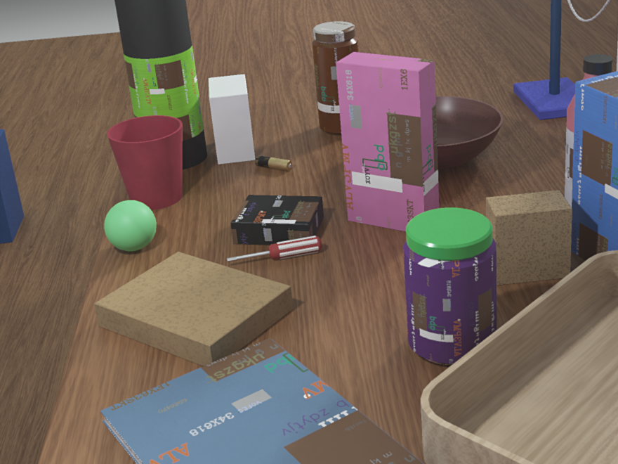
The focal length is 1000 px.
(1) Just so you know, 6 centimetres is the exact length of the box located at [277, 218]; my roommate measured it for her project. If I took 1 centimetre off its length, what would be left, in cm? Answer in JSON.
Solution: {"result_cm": 5}
